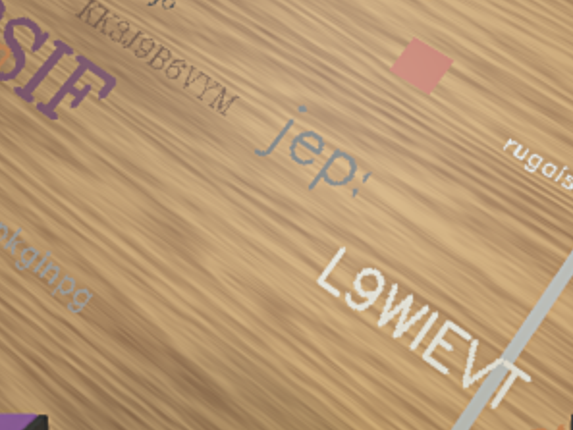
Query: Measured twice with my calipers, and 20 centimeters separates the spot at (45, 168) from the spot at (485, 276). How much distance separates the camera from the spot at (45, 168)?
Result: The depth is 32.6 centimeters.
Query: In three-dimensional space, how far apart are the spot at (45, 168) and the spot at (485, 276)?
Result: It comes to 20 centimeters.
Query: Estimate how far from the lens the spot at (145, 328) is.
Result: 29.5 centimeters.
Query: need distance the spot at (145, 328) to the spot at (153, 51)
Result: Straight line: 12.7 centimeters.
